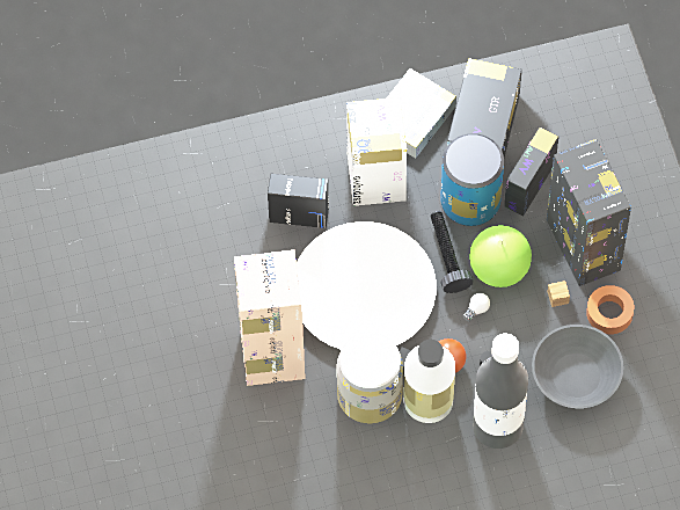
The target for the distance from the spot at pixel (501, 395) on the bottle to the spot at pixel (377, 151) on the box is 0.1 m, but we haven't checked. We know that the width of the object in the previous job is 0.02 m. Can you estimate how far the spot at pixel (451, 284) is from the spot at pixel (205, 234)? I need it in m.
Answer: 0.31
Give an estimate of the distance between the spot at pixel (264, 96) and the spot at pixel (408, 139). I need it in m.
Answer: 1.02
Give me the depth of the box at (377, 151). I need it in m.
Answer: 3.67
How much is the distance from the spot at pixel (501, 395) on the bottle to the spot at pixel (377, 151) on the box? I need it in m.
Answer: 0.35
